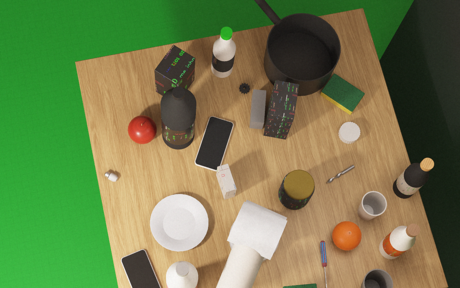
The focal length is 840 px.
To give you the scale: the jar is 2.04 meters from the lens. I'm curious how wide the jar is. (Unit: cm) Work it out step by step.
Depth = 204.0 cm, as given
Endpoints: (282, 182), (311, 197)
Span in pixels = √((311 - 282)² + (197 - 182)²) = 33 px
True span = depth · span in pixels / focal length = 204.0 · 33 / 840 = 8.0 cm
